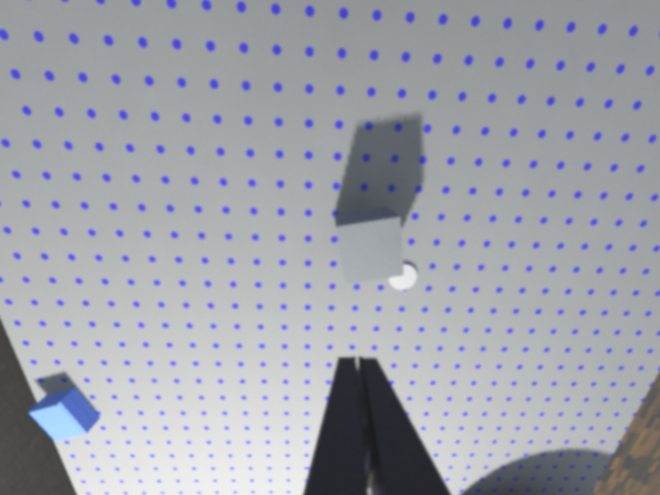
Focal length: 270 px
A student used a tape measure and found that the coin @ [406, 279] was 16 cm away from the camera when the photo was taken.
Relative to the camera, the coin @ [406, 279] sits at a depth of 16 cm.
